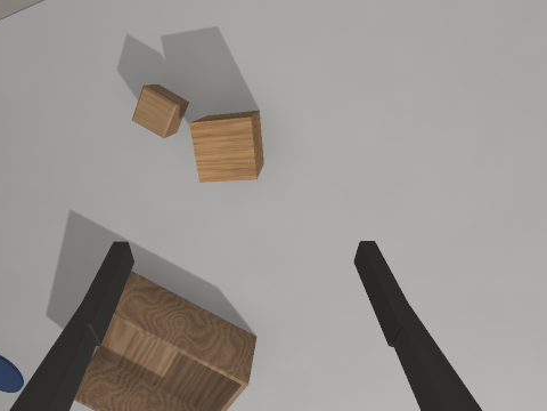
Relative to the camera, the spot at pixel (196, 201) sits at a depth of 28.6 cm.
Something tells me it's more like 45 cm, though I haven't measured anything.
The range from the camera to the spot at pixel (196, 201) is 28.6 cm.
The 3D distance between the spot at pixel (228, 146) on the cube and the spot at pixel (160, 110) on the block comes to 6.5 cm.
